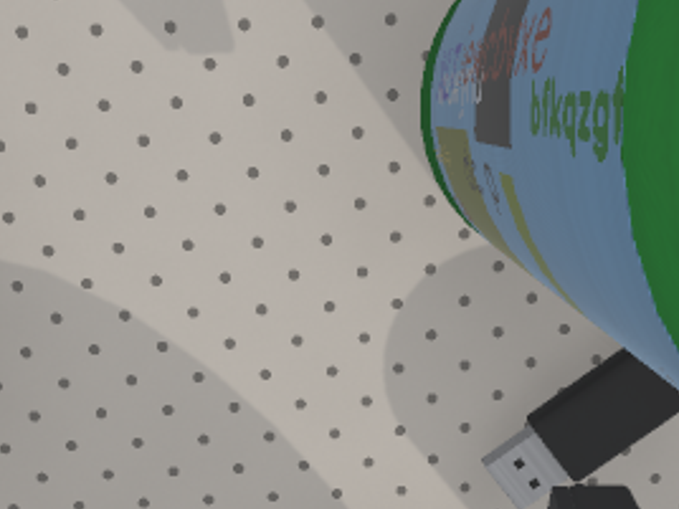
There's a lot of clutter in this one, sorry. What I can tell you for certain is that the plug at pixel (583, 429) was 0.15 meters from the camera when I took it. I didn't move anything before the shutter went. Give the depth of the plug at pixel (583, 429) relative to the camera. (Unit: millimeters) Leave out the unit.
150
